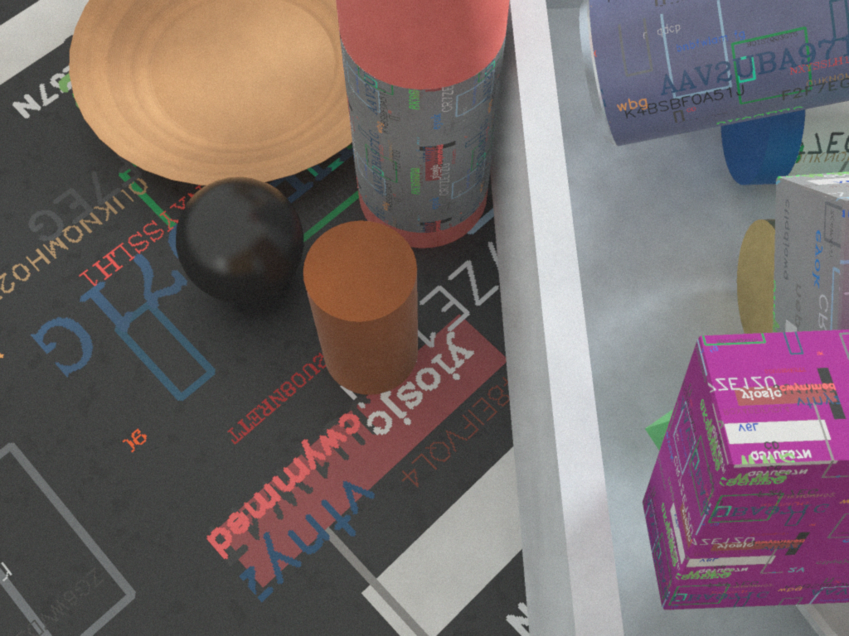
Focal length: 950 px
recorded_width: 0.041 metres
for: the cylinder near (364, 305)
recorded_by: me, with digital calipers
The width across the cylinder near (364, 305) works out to 0.041 metres.
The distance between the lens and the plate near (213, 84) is 0.489 metres.
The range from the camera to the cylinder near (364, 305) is 0.354 metres.
